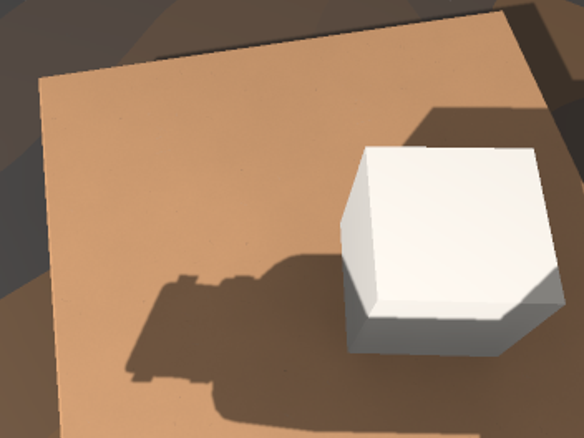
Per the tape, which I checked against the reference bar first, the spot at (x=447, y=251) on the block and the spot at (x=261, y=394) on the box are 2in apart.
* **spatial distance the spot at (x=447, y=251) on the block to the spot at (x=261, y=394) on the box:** 2in.
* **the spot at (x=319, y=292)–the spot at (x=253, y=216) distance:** 1in.
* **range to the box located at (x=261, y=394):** 5.7in.
